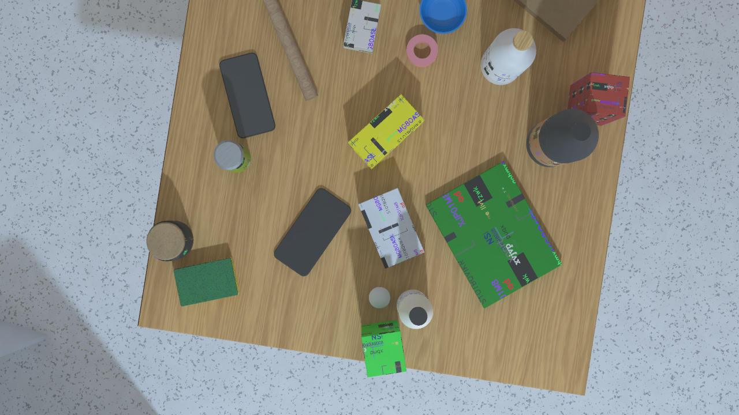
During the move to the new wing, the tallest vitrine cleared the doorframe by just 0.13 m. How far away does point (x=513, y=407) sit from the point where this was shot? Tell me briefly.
It's about 3.07 m away.
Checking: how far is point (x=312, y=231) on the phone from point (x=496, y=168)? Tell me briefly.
It comes to 0.36 m.
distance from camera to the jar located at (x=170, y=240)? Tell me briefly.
It's roughly 2.02 m from the lens.
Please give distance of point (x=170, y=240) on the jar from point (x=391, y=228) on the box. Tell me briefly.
Close to 0.4 m.
